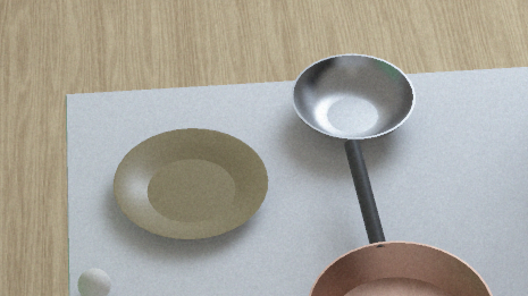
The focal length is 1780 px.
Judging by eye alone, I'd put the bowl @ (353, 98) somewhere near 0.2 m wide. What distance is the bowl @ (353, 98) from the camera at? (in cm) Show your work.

Real size ≈ 17.3 cm
Edge pixels: (292, 98), (415, 98)
Size in pixels = 415 - 292 = 123 px
Depth = focal length * real size / size in pixels = 1780 * 17.3 / 123 = 250.4 cm
